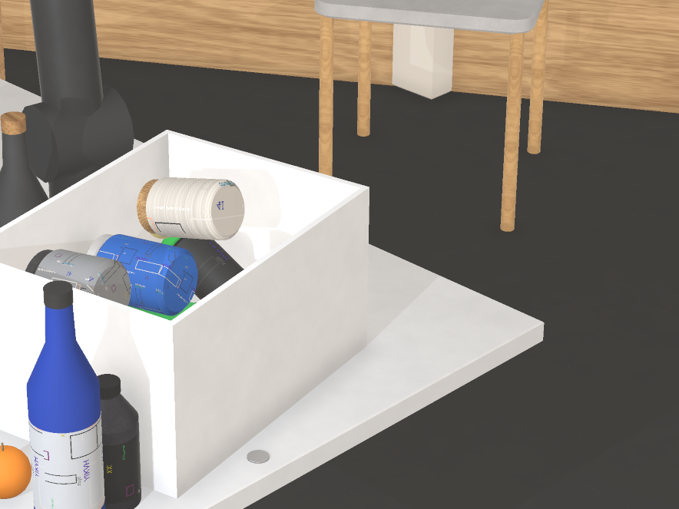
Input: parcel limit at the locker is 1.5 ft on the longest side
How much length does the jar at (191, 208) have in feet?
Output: 0.4 ft.
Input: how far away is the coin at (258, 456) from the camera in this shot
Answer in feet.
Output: 8.1 ft.
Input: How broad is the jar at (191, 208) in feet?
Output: 0.2 ft.
